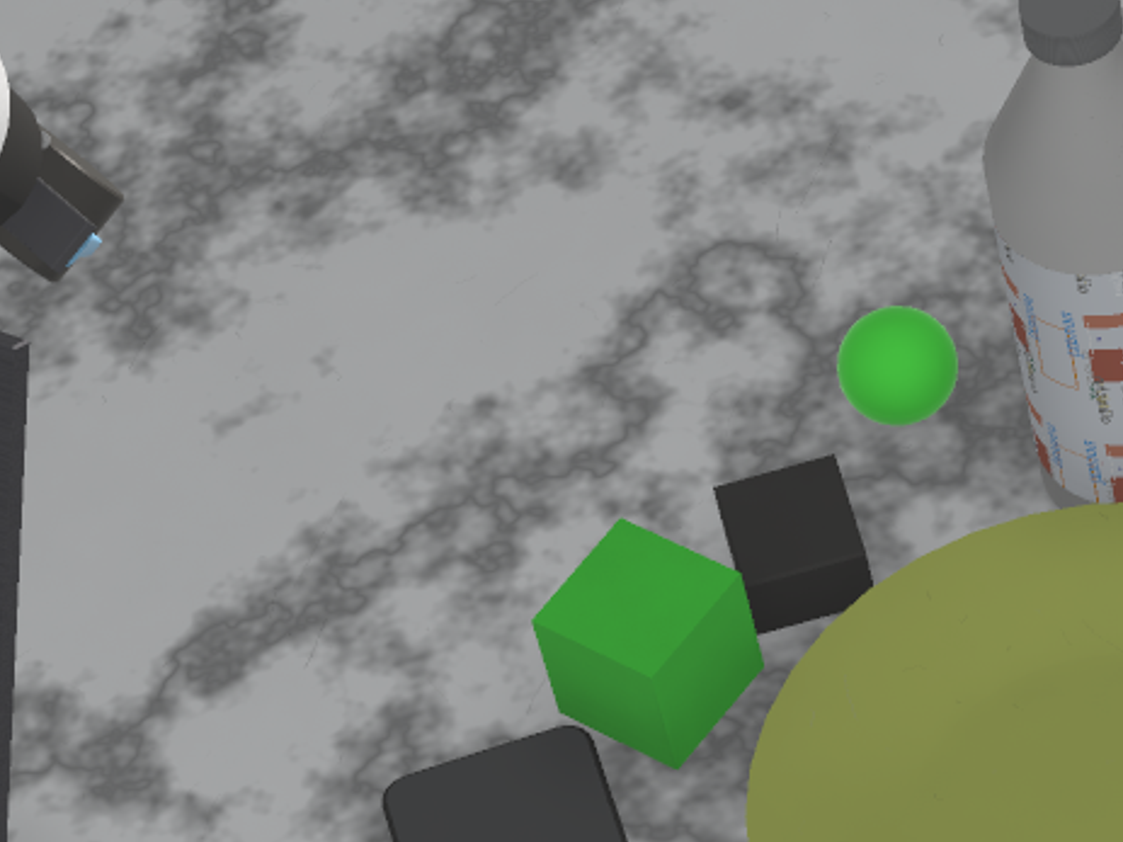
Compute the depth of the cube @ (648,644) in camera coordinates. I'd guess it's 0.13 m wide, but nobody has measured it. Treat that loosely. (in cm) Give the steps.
Physical size: about 6.6 cm
Endpoints: (571, 576), (727, 707)
Size in pixels = sqrt((727 - 571)^2 + (707 - 576)^2) = 204 px
Focal length: about 5530 px
Depth = focal length * physical size / size in pixels = 5530 * 6.6 / 204 = 178.9 cm
